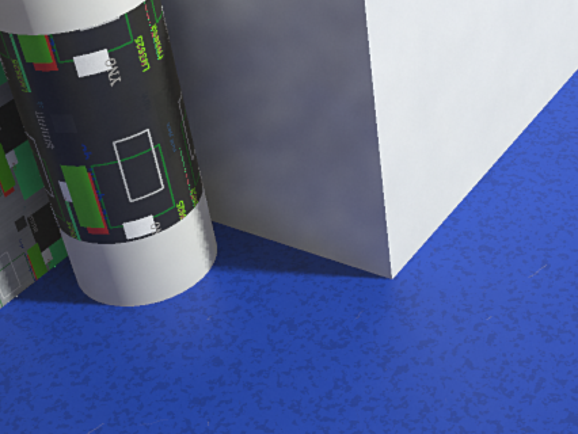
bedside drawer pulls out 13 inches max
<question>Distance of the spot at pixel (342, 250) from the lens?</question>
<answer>19.8 inches</answer>
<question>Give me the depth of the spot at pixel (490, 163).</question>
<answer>22 inches</answer>
